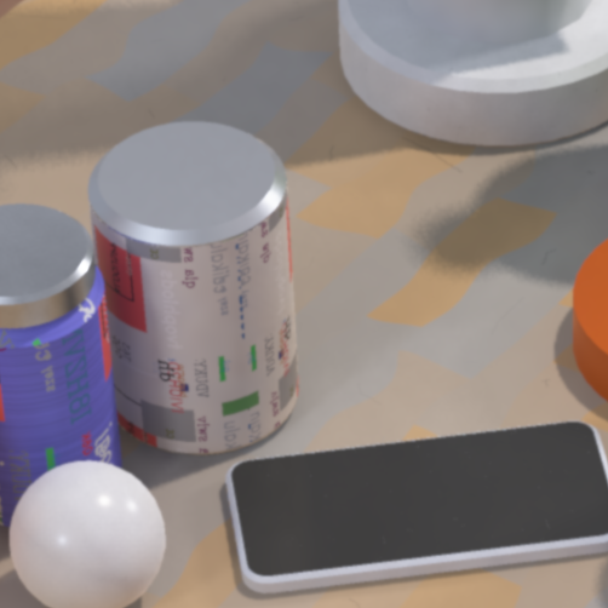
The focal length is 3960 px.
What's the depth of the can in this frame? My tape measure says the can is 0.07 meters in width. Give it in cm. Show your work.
Actual size = 7.0 cm, as given
Opposite edges: (105, 297), (292, 278)
Size in pixels = √((292 − 105)² + (297 − 278)²) = 188 px
Distance from the camera = focal length × actual size ÷ size in pixels = 3960 × 7.0 ÷ 188 = 147.4 cm
